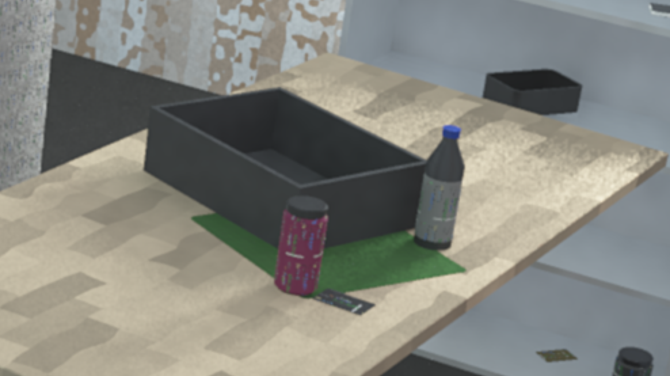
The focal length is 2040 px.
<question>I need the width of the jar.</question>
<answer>About 0.07 m</answer>
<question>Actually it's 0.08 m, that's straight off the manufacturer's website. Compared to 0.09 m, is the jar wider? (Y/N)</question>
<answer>N</answer>
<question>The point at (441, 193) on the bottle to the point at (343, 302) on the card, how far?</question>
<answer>About 0.38 m</answer>
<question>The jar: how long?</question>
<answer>About 0.18 m</answer>
